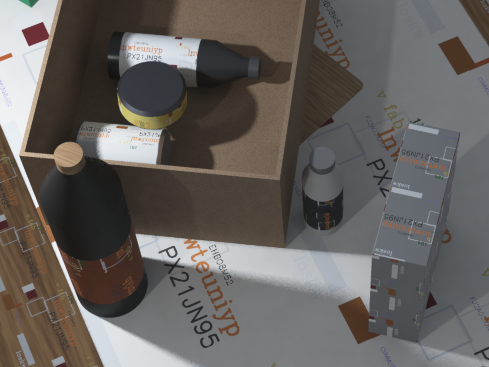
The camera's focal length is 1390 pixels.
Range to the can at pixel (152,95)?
1.71 m

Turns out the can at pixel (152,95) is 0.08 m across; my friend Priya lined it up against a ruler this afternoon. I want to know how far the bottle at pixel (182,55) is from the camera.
1.69 m

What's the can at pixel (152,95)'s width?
0.08 m

